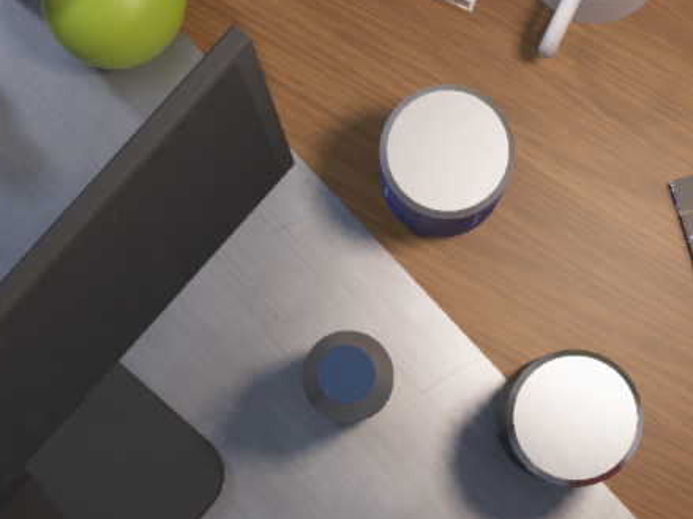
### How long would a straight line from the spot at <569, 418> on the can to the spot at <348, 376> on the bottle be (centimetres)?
12.5

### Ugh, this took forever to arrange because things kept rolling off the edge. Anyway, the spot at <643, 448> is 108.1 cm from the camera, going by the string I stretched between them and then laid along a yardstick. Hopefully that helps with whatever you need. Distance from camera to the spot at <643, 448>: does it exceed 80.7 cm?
yes

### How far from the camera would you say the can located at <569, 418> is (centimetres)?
97.4

